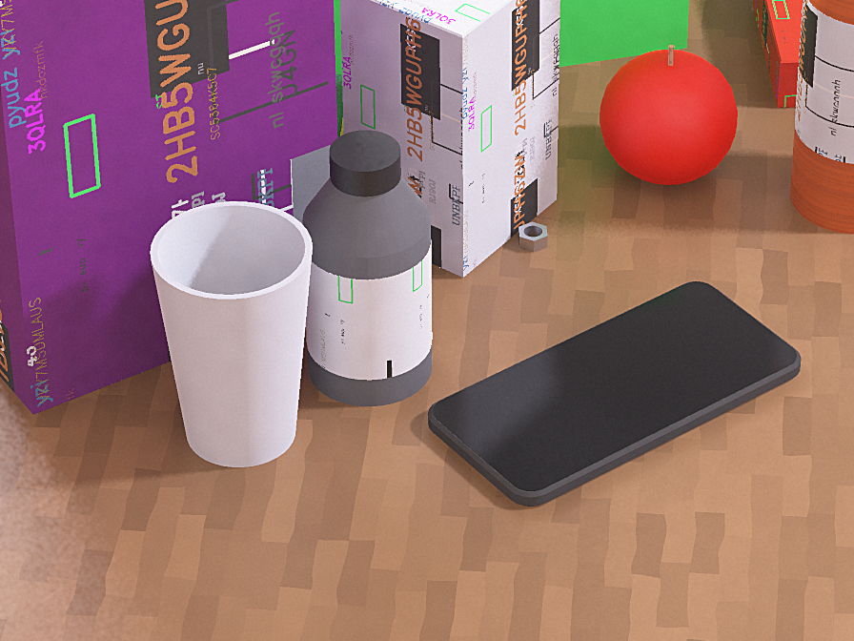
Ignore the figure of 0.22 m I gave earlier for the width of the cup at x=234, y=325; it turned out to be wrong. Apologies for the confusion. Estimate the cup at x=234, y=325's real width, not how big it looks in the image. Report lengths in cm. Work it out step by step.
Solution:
Depth ≈ 149.5 cm
Endpoints: (168, 347), (305, 320)
Apparent size = √((305 − 168)² + (347 − 320)²) = 140 px
Focal length ≈ 3600 px
Actual size = depth × apparent size / focal length = 149.5 × 140 / 3600 = 5.8 cm
